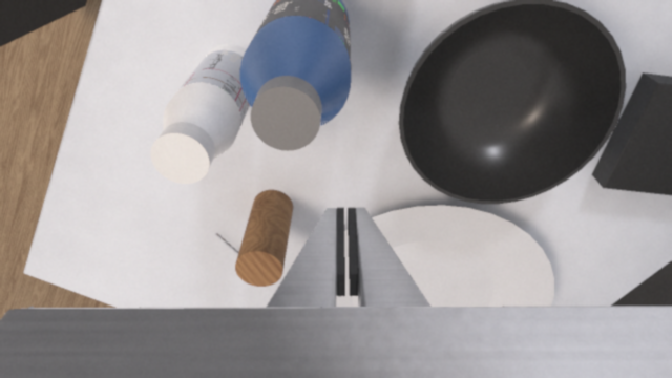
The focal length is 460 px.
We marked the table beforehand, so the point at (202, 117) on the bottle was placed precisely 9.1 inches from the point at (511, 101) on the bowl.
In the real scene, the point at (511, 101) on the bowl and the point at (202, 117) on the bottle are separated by 9.1 inches, point to point.
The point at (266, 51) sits 8.5 inches from the camera.
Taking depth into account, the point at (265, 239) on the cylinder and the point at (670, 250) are 14.9 inches apart.
